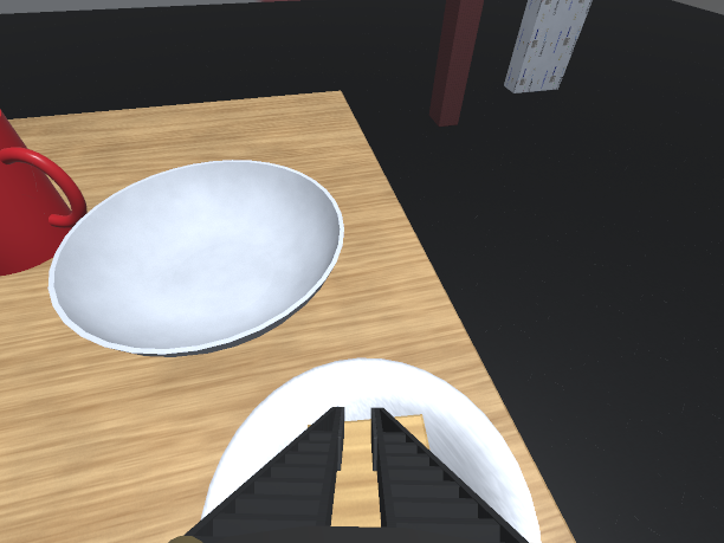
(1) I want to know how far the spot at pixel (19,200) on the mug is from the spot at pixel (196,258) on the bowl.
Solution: Approx. 5 inches
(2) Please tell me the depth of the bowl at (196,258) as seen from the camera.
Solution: Approx. 11.7 inches
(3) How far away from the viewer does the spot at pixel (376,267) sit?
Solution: Approx. 11.7 inches
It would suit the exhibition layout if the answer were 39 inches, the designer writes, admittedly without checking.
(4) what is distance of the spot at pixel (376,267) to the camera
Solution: Approx. 11.7 inches
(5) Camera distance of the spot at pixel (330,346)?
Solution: Approx. 9.8 inches
